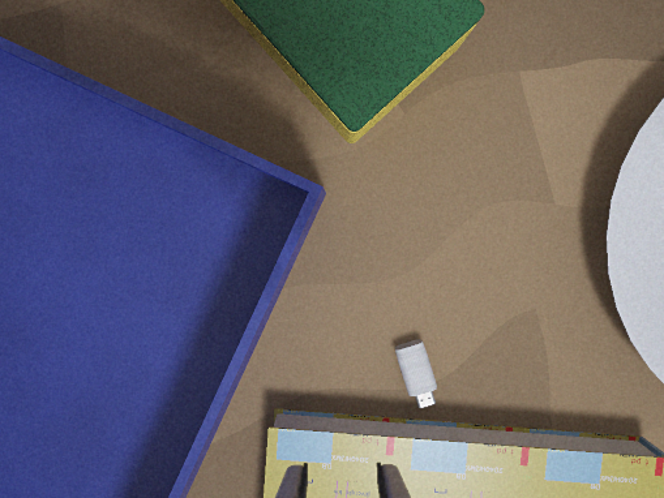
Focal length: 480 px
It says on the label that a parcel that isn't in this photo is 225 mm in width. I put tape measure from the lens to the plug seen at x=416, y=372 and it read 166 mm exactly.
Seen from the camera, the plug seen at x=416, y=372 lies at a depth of 166 mm.
